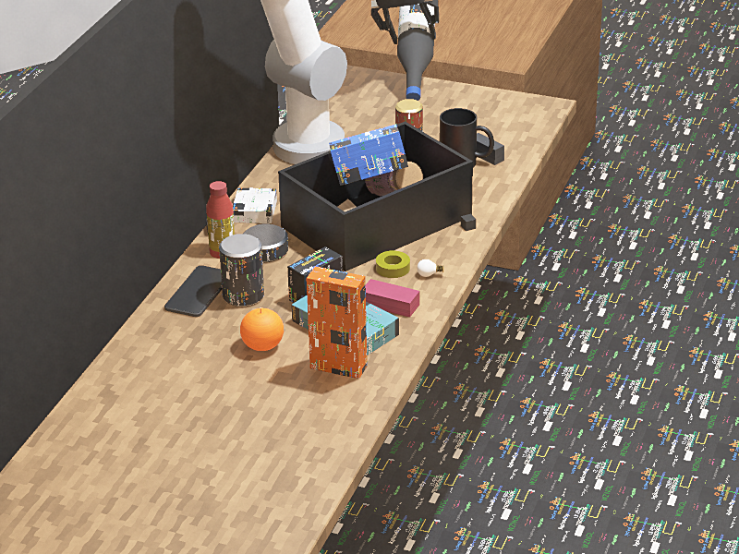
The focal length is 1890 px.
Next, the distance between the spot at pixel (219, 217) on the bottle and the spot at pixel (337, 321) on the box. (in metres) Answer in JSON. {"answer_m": 0.42}
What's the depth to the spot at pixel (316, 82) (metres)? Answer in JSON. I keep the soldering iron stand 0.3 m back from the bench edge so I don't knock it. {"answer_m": 3.64}
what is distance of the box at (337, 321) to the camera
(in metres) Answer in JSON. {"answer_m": 3.1}
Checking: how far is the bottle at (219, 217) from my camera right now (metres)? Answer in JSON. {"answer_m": 3.41}
